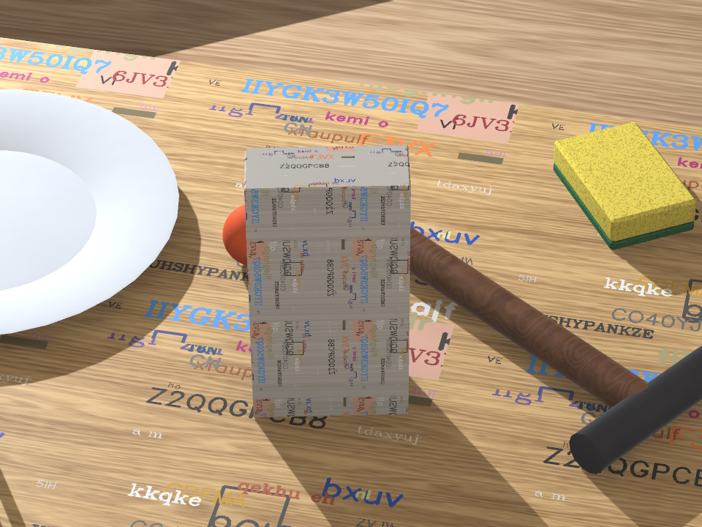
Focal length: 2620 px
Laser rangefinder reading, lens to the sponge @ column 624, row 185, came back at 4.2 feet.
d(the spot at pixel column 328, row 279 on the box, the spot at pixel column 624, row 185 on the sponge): 0.7 feet
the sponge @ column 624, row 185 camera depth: 4.2 feet
